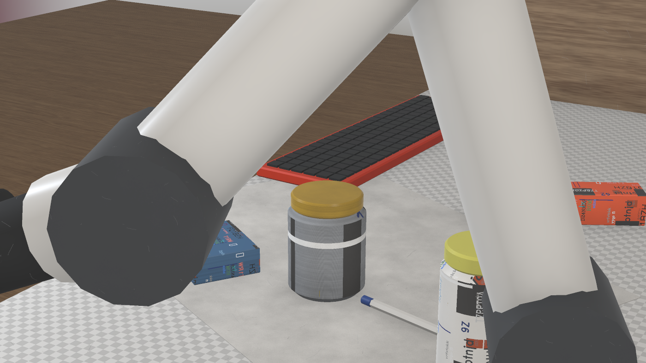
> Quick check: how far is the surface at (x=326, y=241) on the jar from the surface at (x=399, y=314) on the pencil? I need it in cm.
roughly 9.6 cm
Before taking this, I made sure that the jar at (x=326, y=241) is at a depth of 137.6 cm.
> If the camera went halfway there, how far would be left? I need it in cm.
68.8 cm
